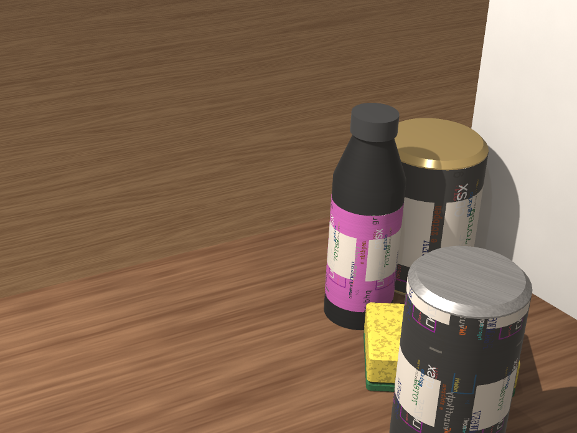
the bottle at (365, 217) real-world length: 15.5 cm
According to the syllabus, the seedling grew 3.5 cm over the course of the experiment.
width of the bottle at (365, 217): 4.6 cm
